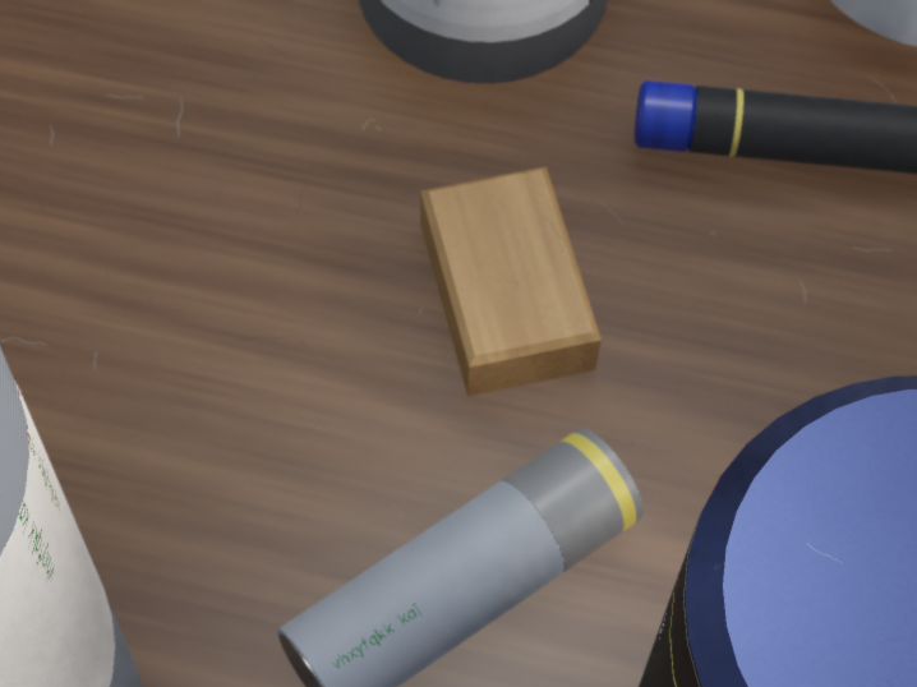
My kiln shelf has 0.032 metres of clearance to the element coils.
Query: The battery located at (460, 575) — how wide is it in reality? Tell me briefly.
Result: Around 0.021 metres, I'd say.
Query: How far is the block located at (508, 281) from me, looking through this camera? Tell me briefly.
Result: 0.362 metres or so.
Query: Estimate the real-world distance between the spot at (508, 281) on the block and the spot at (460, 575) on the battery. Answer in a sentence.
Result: It's about 0.065 metres.
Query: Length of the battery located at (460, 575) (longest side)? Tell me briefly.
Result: 0.071 metres or so.
